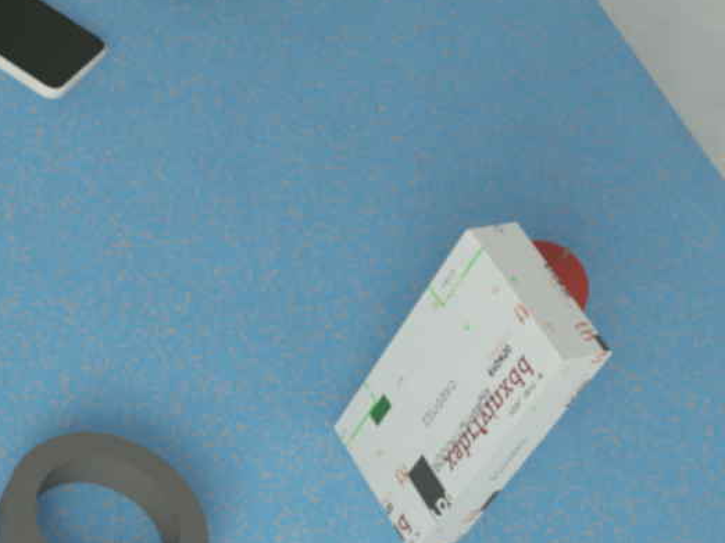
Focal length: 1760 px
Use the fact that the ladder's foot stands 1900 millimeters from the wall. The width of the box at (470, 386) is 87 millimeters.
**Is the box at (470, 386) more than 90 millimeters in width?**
No

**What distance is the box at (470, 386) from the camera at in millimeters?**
That's 844 millimeters.

